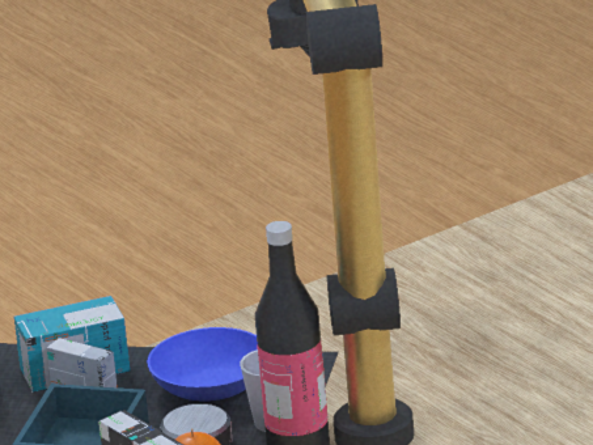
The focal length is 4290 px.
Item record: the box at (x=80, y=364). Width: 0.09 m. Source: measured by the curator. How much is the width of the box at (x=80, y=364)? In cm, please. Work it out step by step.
Physical span ~ 9.0 cm, as given
Answer: 9.0 cm
